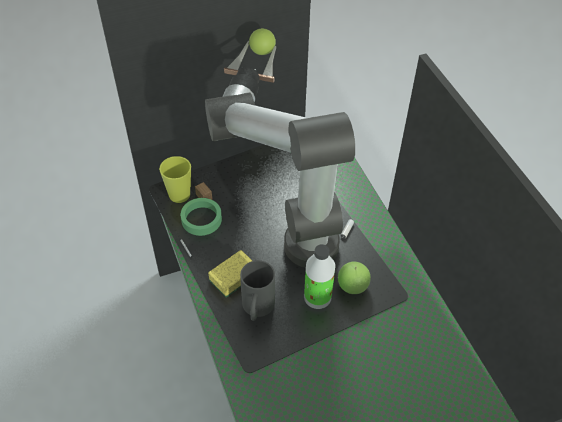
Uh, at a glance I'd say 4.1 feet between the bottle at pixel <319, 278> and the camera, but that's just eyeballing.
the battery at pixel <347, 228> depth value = 5.4 feet
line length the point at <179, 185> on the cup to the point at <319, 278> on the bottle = 1.4 feet
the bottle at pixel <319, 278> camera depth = 4.7 feet
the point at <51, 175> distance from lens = 9.2 feet
